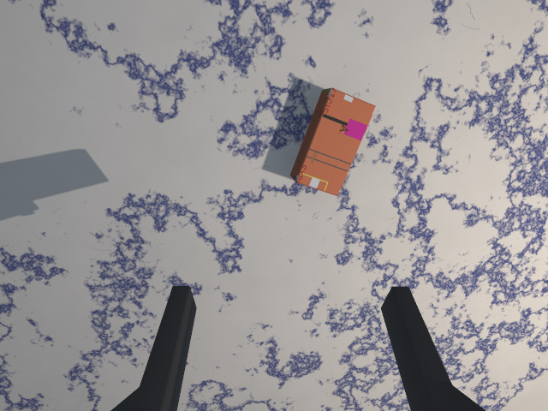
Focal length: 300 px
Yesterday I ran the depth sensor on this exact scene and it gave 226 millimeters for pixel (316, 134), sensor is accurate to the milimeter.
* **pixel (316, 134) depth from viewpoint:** 226 millimeters
